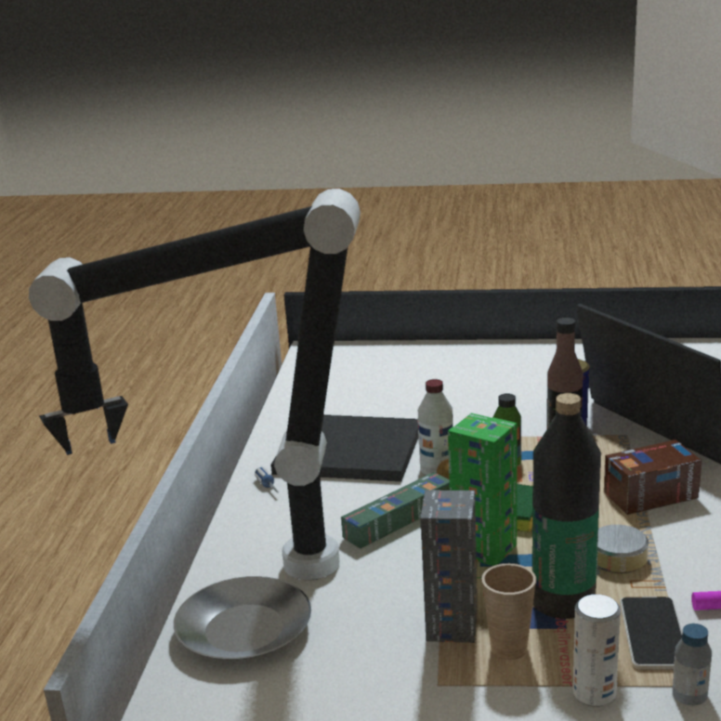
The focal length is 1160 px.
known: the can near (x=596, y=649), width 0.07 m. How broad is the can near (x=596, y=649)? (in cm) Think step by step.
Real span = 7.0 cm (from the question)
No estimate is needed, so the answer is 7.0 cm.
